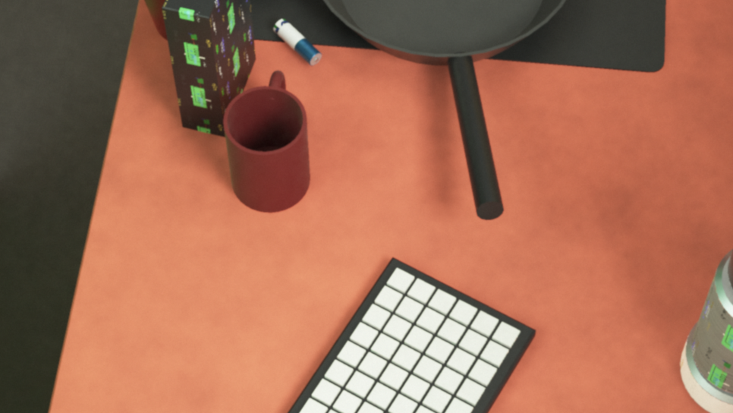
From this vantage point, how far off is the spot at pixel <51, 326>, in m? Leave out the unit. 2.25
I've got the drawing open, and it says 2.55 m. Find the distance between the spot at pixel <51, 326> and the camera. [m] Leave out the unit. 2.55
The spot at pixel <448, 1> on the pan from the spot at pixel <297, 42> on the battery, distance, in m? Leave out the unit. 0.16
